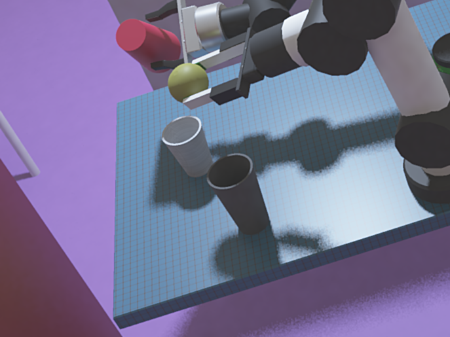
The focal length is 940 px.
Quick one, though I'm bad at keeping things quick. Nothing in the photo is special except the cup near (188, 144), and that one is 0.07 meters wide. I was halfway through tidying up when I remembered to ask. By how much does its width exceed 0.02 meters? 0.05 meters
